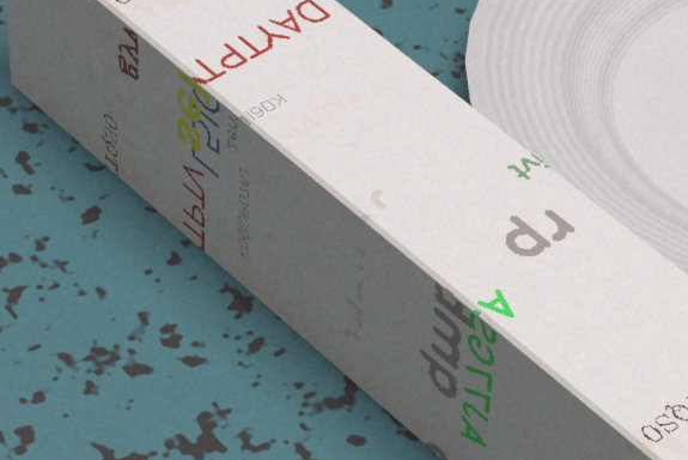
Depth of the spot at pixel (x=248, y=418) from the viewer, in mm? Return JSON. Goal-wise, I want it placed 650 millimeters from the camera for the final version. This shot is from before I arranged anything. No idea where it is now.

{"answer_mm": 588}

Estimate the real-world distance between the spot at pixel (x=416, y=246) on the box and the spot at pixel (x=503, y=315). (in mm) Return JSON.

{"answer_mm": 22}

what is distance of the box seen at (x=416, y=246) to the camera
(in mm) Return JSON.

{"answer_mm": 558}

